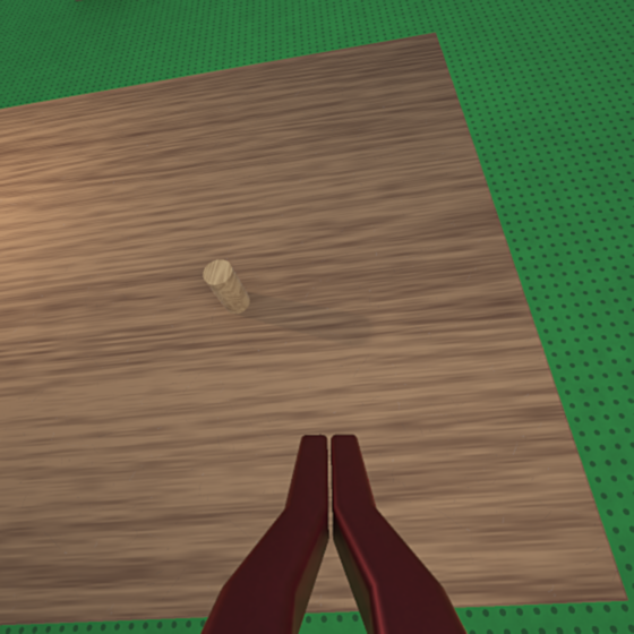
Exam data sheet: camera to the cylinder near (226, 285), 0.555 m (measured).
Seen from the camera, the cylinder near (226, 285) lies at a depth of 0.555 m.
